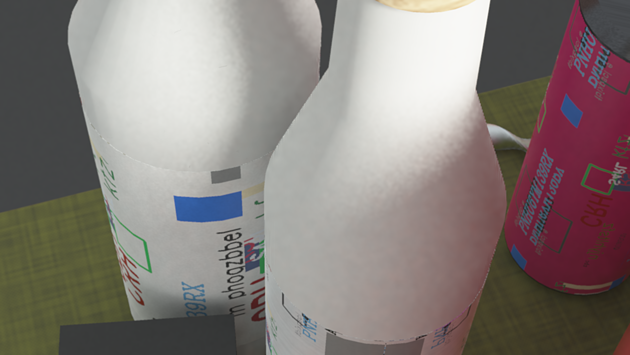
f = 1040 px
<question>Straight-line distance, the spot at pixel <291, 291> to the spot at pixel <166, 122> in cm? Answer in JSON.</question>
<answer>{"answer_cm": 5.3}</answer>
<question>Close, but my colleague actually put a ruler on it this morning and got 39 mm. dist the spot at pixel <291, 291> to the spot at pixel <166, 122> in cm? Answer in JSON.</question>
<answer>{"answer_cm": 3.9}</answer>
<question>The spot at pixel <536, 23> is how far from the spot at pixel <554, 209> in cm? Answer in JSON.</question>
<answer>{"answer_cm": 96.3}</answer>
